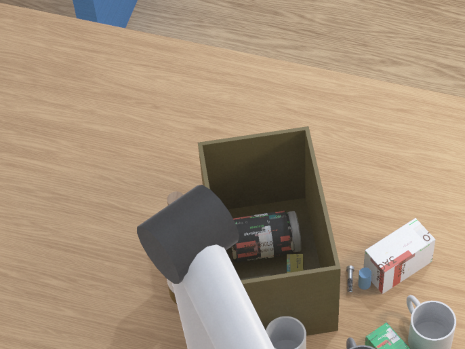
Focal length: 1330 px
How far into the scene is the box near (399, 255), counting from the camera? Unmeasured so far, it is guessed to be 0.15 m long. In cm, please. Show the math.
Actual size: about 12.8 cm
Endpoints: (371, 273), (430, 234)
Size in pixels = sqrt((430 - 371)^2 + (273 - 234)^2) = 71 px
Depth = focal length * actual size / size in pixels = 1330 * 12.8 / 71 = 239.8 cm
